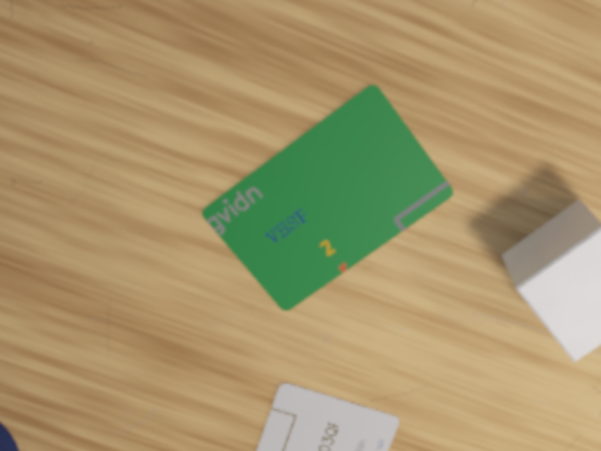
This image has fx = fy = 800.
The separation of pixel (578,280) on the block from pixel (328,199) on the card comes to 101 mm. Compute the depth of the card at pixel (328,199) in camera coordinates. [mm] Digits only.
315

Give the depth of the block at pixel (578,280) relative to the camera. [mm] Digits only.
275

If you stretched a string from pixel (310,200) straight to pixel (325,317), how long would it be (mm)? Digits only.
50

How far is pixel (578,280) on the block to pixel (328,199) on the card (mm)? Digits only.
101

